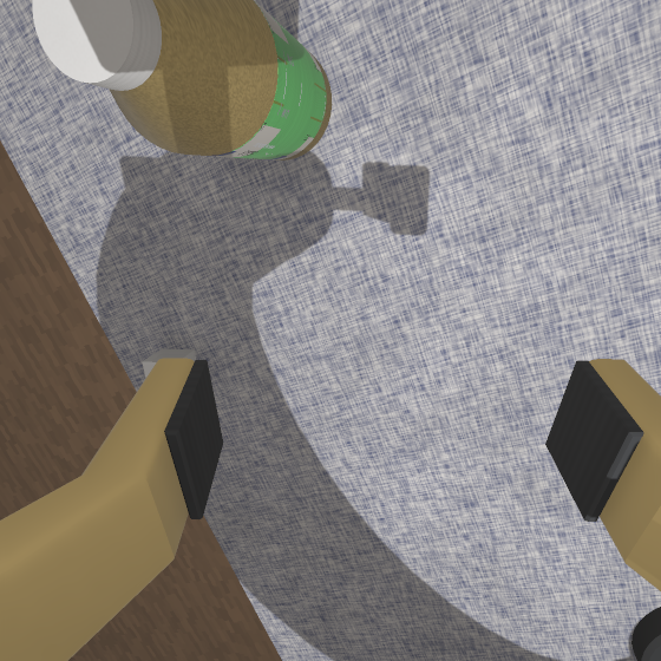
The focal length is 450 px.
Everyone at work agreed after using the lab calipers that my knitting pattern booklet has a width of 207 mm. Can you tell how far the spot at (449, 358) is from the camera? 295 mm
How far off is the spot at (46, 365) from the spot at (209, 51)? 1498 mm
